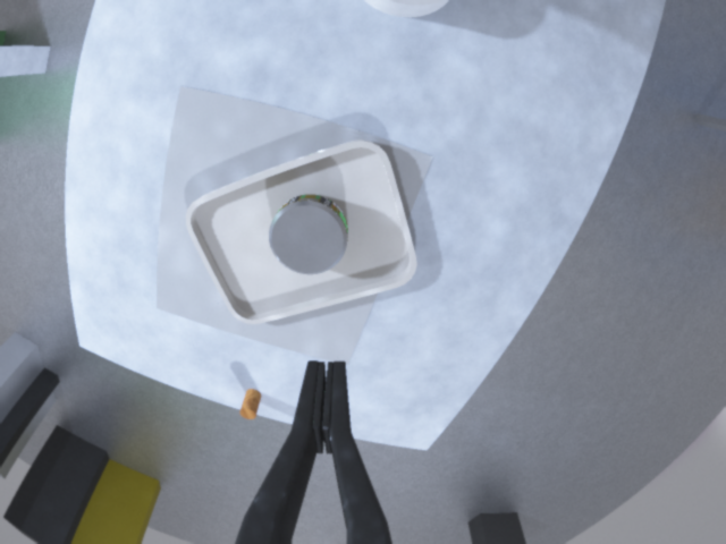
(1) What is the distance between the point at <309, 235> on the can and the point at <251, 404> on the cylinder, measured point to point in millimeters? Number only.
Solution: 297
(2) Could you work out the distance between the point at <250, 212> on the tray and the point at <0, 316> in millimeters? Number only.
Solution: 2503
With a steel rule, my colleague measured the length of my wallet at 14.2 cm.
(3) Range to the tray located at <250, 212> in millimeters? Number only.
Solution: 381
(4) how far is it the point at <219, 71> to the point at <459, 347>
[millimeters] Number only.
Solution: 470
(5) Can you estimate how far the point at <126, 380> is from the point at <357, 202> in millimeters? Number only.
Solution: 1885
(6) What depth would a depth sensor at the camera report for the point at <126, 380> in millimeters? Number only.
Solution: 1555
